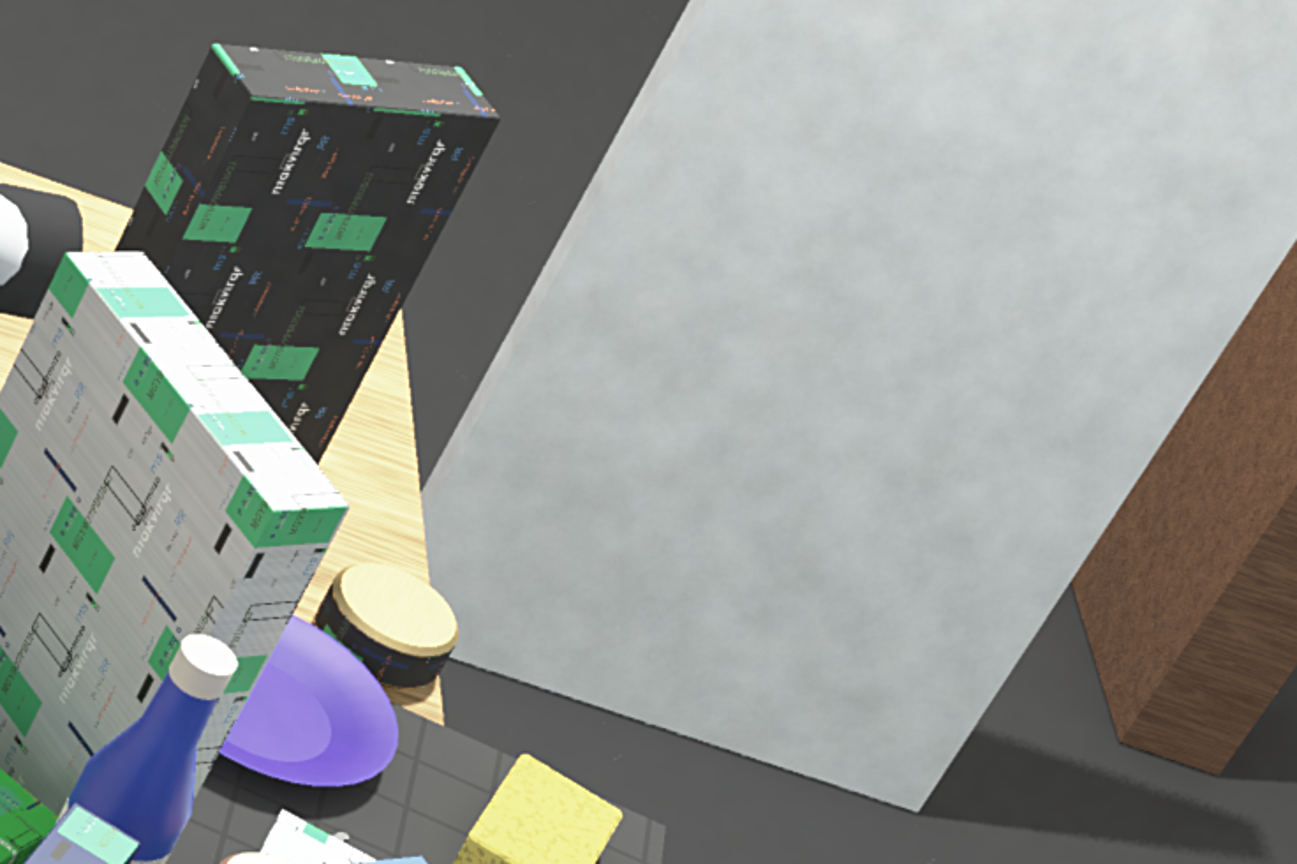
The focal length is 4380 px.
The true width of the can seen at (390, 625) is 9 cm.
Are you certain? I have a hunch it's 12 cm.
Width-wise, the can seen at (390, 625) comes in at 9 cm.
